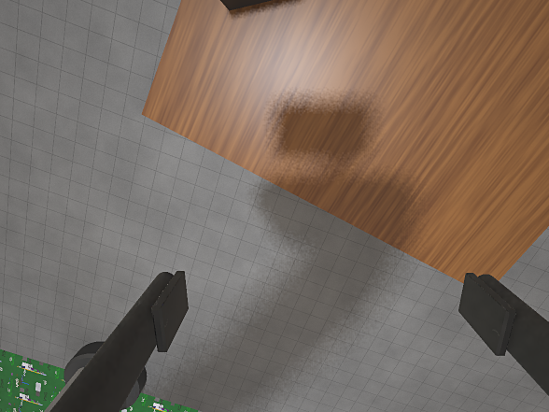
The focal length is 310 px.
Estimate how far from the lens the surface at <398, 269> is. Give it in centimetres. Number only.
31.3
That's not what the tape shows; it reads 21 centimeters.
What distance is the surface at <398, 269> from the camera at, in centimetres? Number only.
21
